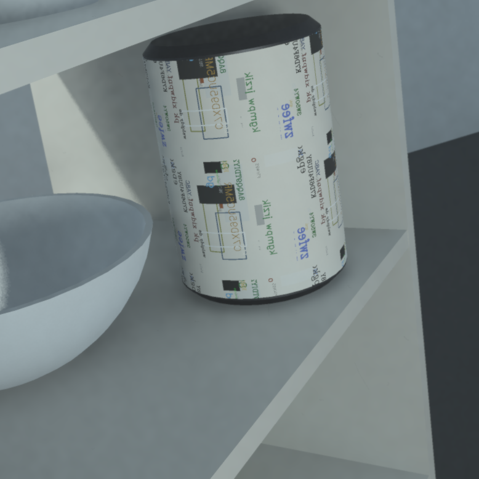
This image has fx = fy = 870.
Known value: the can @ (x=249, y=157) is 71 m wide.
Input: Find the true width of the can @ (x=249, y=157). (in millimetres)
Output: 71 m can't be right. It looks like about 71 mm.
